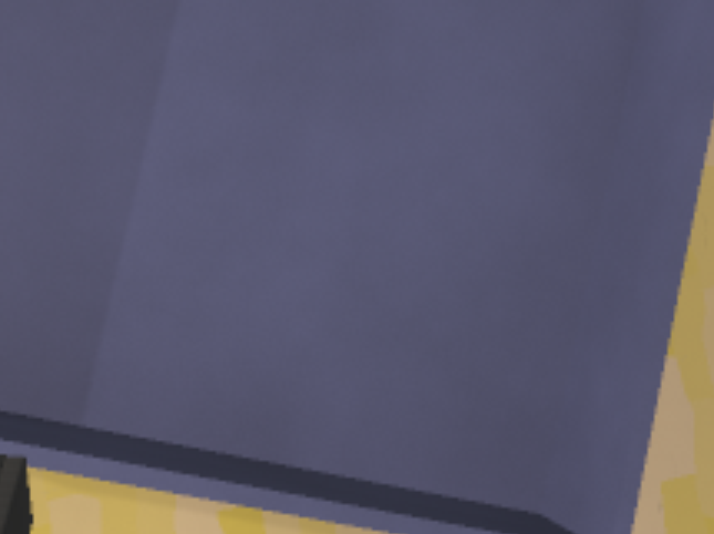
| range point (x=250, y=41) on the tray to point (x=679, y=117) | 10cm |
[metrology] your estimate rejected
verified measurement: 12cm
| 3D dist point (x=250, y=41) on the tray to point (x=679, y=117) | 12cm |
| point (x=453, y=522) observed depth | 31cm |
